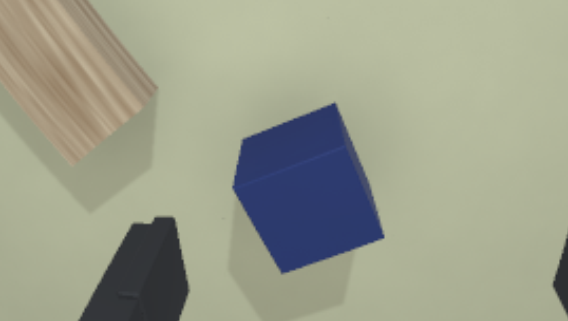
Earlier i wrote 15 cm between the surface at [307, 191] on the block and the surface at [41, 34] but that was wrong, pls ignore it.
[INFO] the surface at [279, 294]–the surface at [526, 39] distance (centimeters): 18.4
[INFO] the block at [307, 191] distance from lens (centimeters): 19
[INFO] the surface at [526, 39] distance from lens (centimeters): 20.6
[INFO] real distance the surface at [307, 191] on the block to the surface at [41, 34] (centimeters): 12.4
